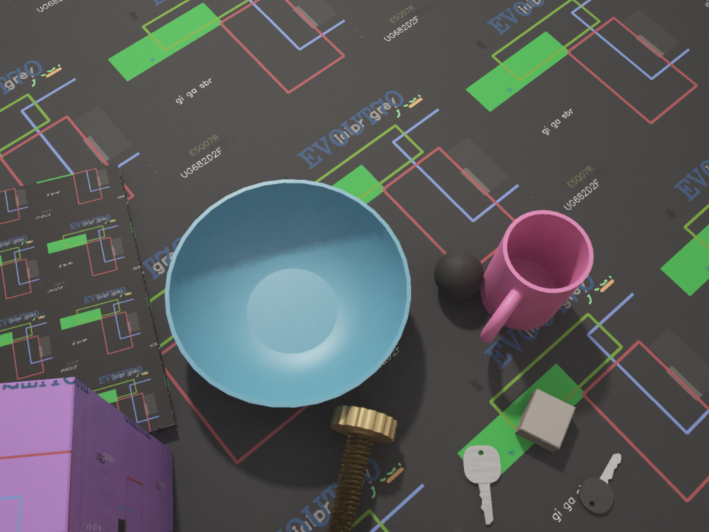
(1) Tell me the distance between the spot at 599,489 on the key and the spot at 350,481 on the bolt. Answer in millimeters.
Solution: A straight line from the spot at 599,489 on the key to the spot at 350,481 on the bolt would be 188 millimetres long.
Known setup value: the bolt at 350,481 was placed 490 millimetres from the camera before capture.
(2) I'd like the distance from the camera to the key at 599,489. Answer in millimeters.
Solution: The key at 599,489 is at a depth of 519 millimetres.
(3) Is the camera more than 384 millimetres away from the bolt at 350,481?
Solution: Yes.
